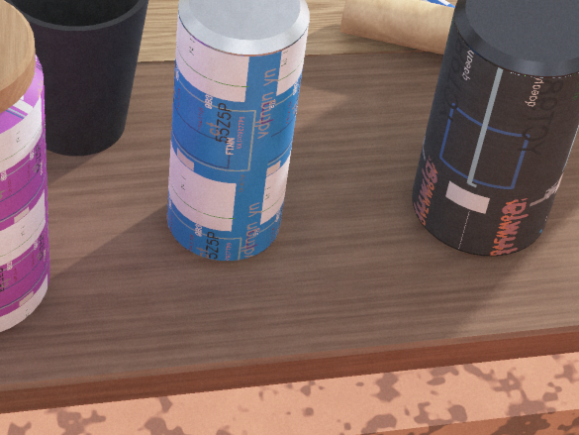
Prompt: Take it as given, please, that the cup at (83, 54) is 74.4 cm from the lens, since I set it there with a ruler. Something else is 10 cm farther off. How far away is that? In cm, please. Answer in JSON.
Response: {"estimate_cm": 84.4}

